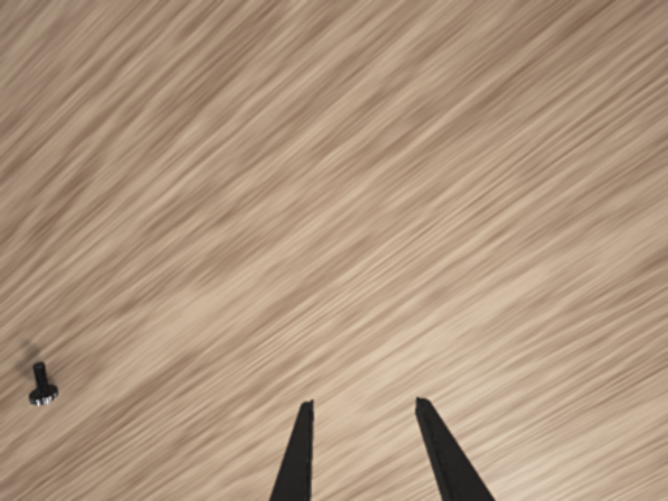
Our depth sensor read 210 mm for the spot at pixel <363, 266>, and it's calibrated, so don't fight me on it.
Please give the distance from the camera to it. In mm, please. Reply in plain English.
The stated value is 210 mm.
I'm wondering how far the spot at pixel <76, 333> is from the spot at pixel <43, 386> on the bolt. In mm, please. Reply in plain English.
I get 38 mm.
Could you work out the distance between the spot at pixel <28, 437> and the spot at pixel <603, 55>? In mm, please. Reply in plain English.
I get 404 mm.
